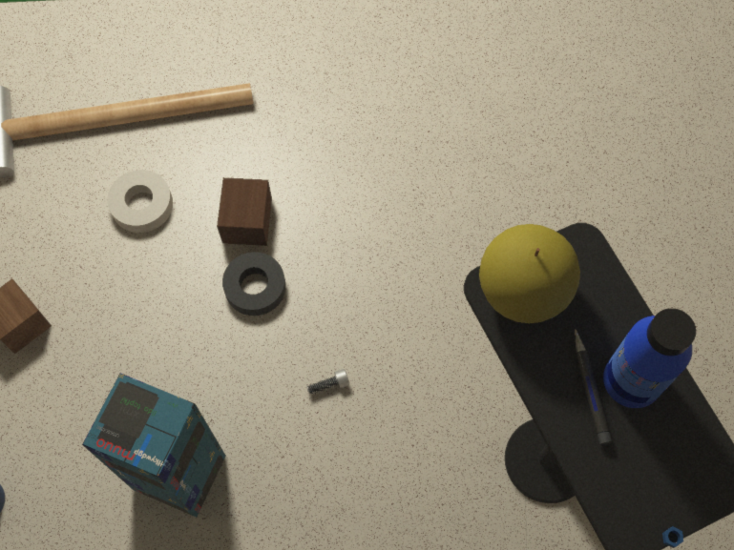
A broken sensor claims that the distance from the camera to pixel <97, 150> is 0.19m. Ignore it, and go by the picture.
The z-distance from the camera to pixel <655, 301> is 1.124m.
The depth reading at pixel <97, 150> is 1.201m.
